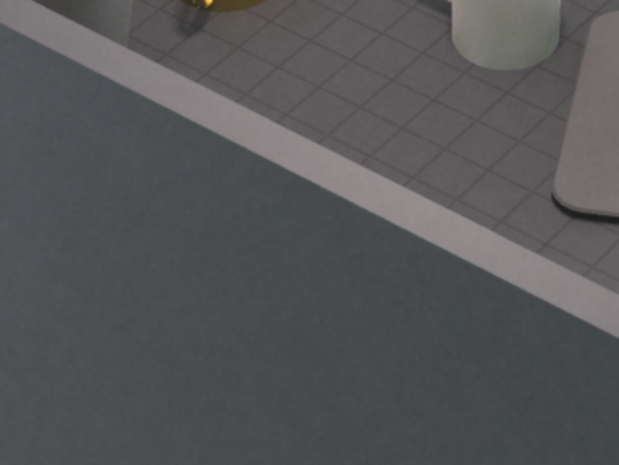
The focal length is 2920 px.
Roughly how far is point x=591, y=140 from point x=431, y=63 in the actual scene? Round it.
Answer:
0.15 m.
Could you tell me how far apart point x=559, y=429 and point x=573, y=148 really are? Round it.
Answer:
0.84 m.
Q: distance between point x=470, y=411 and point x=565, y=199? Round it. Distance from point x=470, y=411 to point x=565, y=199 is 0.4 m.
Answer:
0.4 m.
